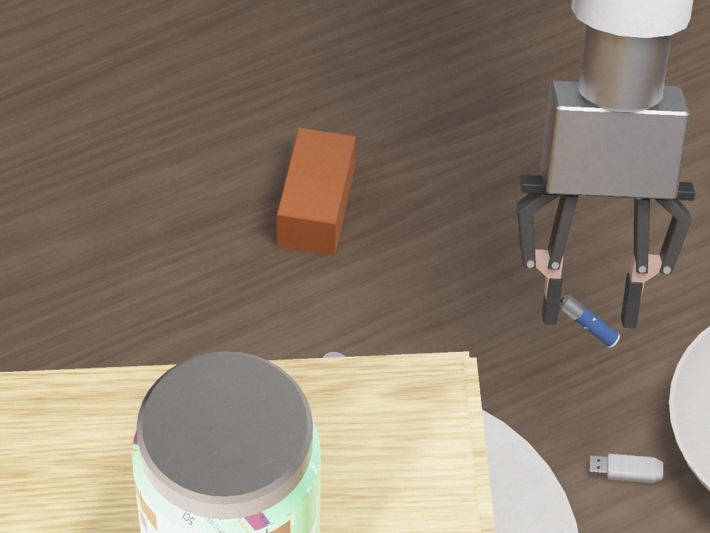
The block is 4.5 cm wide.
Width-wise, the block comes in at 4.5 cm.
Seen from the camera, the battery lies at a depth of 150.3 cm.
